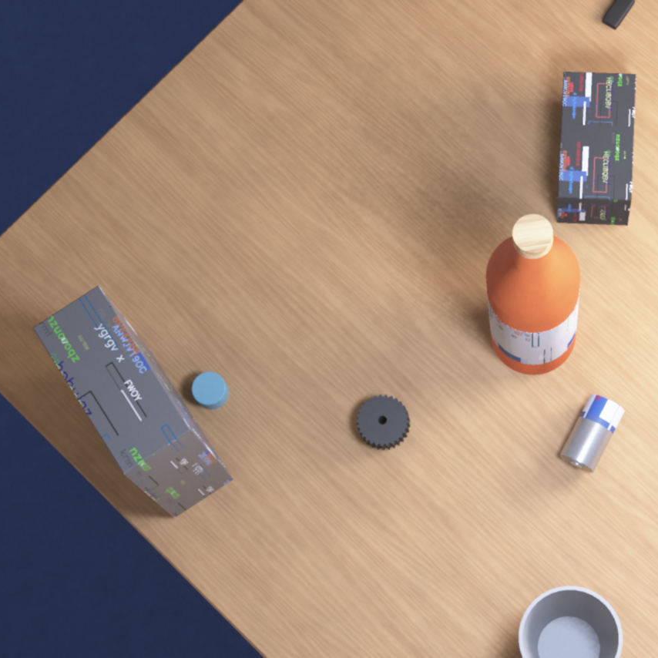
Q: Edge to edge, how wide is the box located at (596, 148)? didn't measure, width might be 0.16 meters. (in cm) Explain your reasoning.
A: Depth ≈ 168.9 cm
Edges: (560, 147), (632, 149)
Apparent size = √((632 - 560)² + (149 - 147)²) = 72 px
Focal length ≈ 1930 px
Physical size = depth · apparent size / focal length = 168.9 · 72 / 1930 = 6.3 cm
